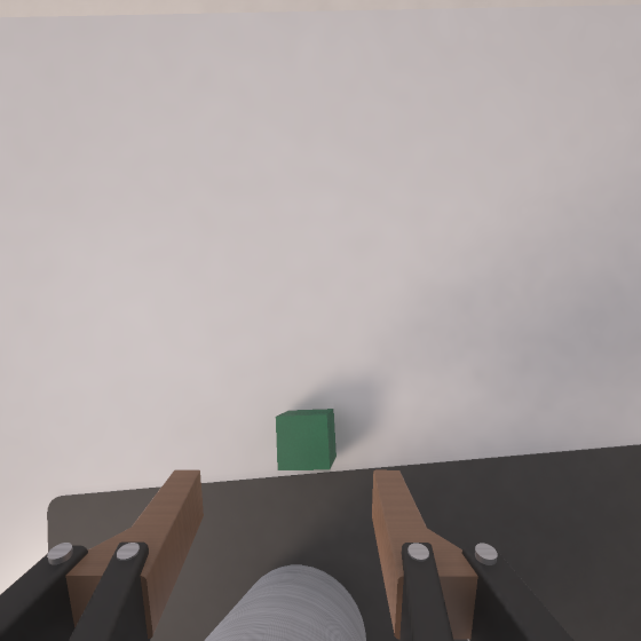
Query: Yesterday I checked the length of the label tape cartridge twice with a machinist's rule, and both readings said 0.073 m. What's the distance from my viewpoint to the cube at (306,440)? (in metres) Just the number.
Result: 0.163
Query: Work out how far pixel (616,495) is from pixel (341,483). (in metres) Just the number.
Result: 0.118
